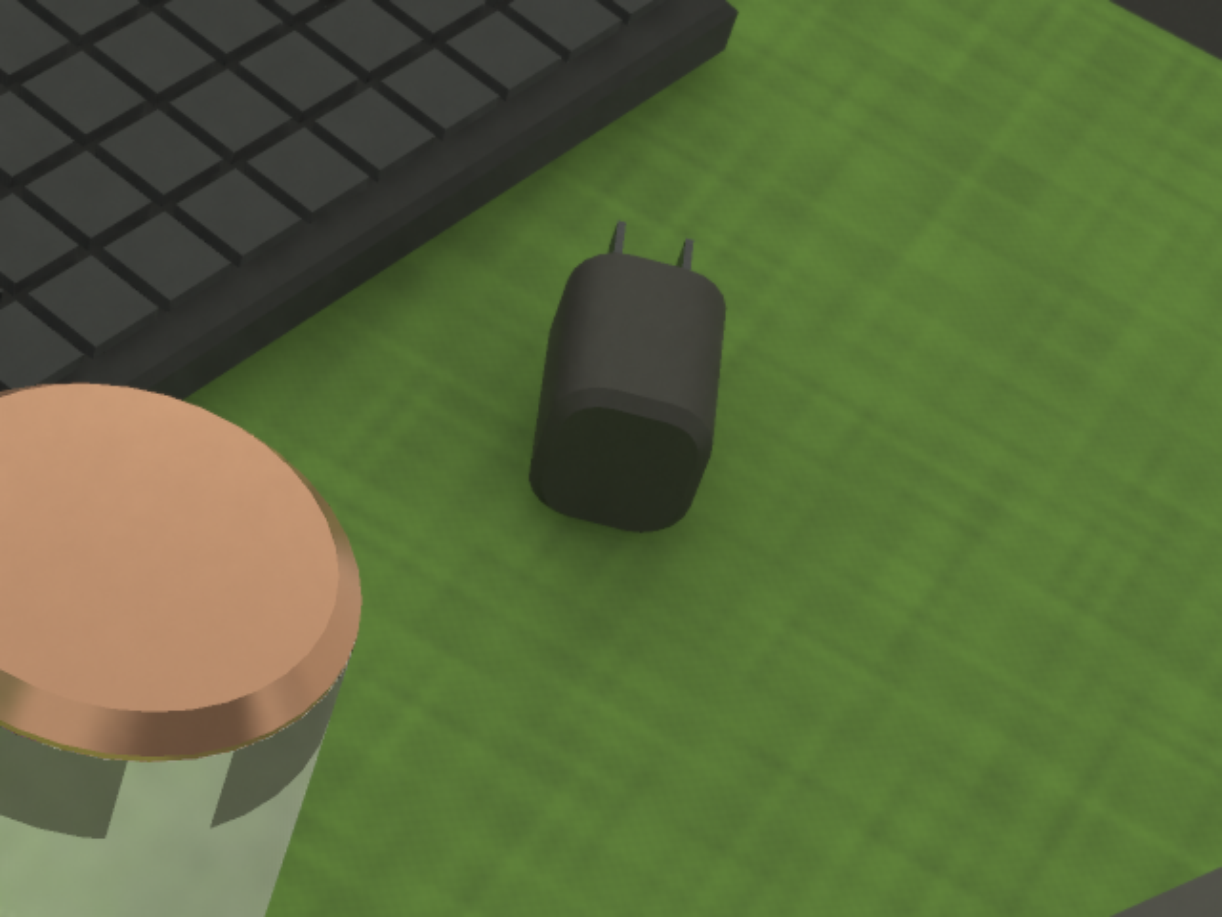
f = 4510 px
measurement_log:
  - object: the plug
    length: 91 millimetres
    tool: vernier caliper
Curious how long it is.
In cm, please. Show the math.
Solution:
Actual size = 9.1 cm (as stated)
There's nothing to calculate: the length is 9.1 cm.
